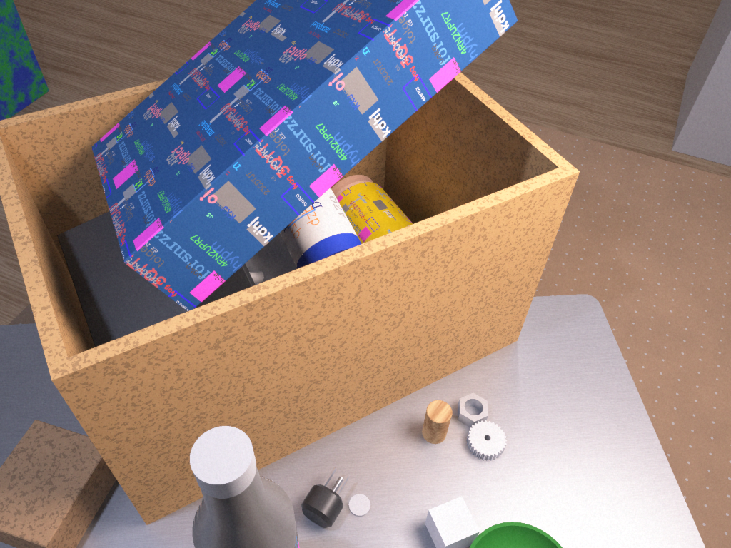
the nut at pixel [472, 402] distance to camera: 57.8 centimeters
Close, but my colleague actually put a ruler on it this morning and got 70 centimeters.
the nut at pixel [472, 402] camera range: 70 centimeters
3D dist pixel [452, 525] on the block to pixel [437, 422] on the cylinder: 10.1 centimeters
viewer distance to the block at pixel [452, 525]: 58.3 centimeters
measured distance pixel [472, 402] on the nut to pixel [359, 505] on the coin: 17.1 centimeters
